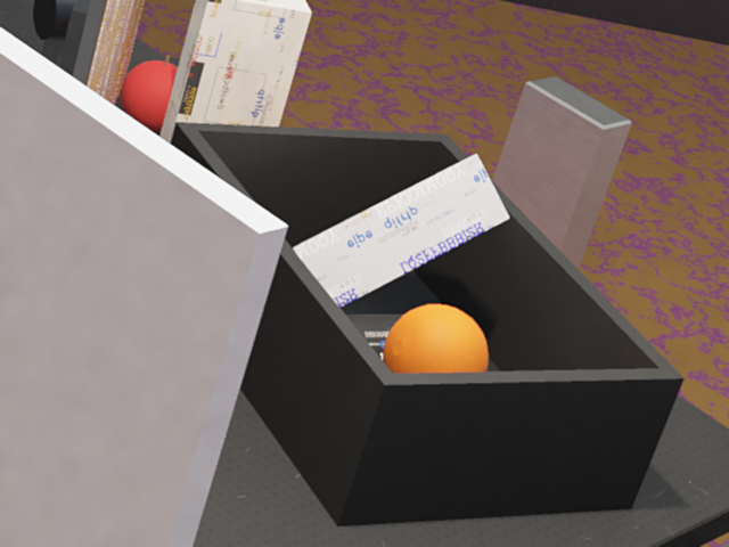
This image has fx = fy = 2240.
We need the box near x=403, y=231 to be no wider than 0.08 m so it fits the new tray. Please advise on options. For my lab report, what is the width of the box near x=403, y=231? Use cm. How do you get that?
Distance from the camera ≈ 172.1 cm
Edges: (384, 200), (417, 264)
Size in pixels = √((417 - 384)² + (264 - 200)²) = 72 px
Real size = distance from the camera × size in pixels / focal length = 172.1 × 72 / 2240 = 5.5 cm
